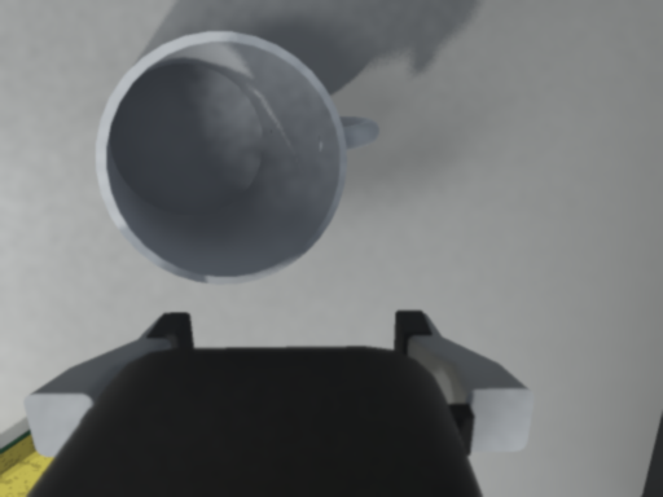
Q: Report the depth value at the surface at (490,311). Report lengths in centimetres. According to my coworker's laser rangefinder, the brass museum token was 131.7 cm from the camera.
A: 40.6 cm.
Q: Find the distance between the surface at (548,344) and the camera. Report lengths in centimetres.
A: 45.3 cm.
